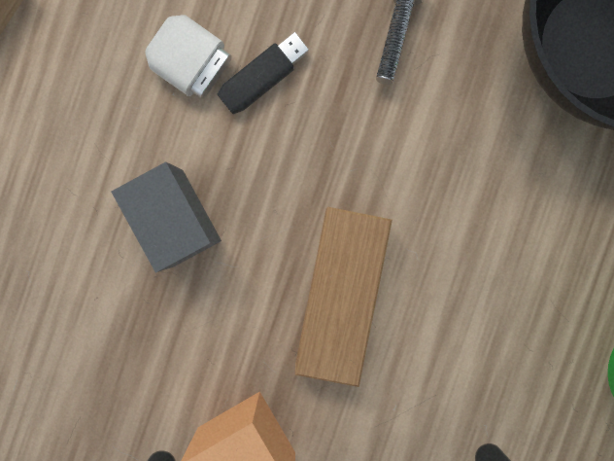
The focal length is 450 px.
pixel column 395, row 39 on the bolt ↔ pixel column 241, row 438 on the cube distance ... 21.3 centimeters
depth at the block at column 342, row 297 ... 22.7 centimeters
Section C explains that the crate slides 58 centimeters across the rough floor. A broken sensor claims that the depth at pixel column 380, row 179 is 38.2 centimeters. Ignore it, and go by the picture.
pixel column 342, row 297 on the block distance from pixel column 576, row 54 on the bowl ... 18.4 centimeters
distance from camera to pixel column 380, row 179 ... 24.7 centimeters
